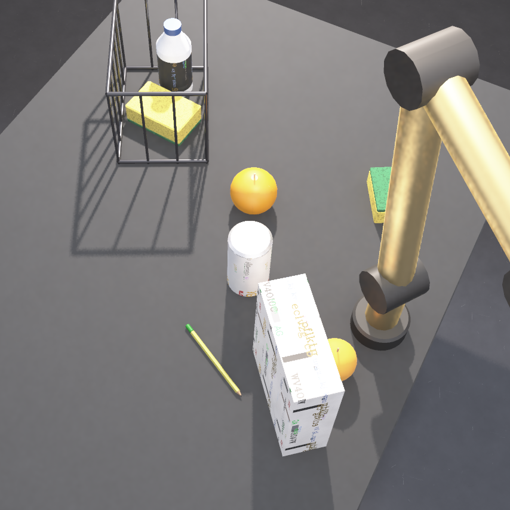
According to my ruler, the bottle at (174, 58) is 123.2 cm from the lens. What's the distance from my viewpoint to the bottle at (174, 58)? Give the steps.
Depth = 123.2 cm (as stated)
There's nothing to calculate: the depth is 123.2 cm.
